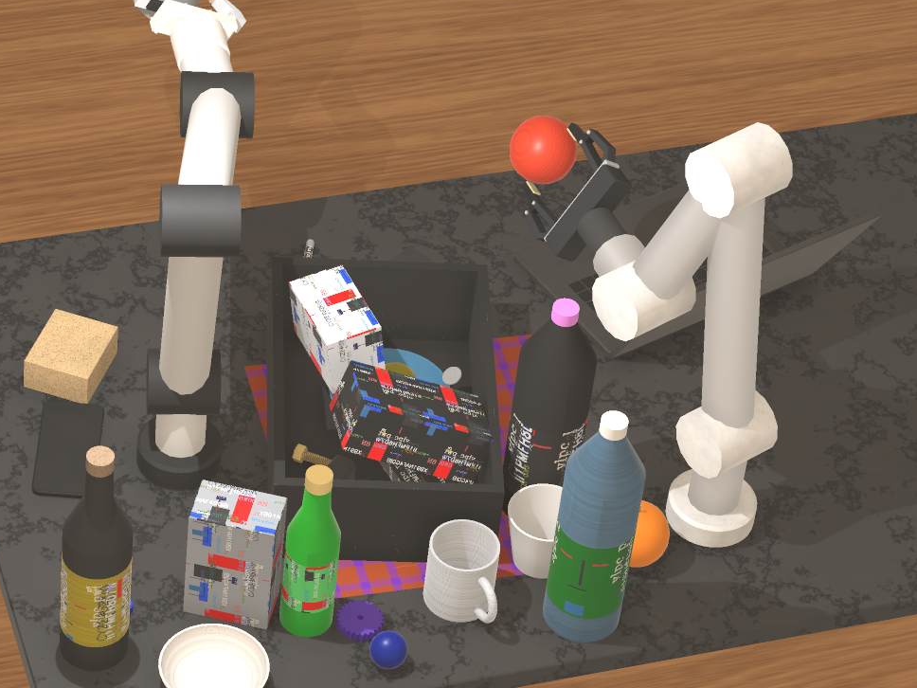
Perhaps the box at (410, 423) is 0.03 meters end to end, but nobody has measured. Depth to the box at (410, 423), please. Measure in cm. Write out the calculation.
Actual size ≈ 18.9 cm
Endpoints: (331, 401), (489, 445)
Apparent size = √((489 - 331)² + (445 - 401)²) = 164 px
Focal length ≈ 3520 px
Distance = focal length × actual size / apparent size = 3520 × 18.9 / 164 = 405.7 cm
